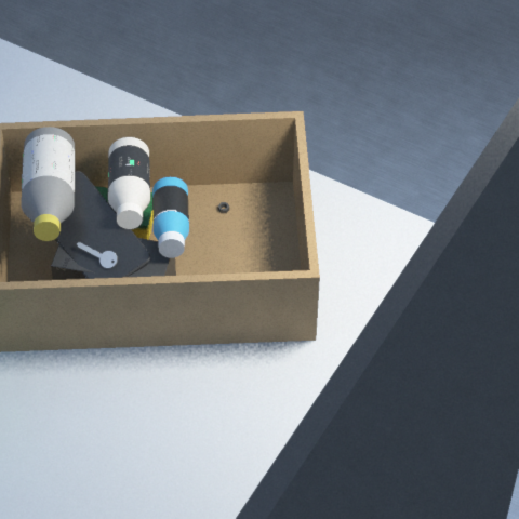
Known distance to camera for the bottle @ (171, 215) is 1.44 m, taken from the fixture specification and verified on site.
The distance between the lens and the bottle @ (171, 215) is 1.44 m.
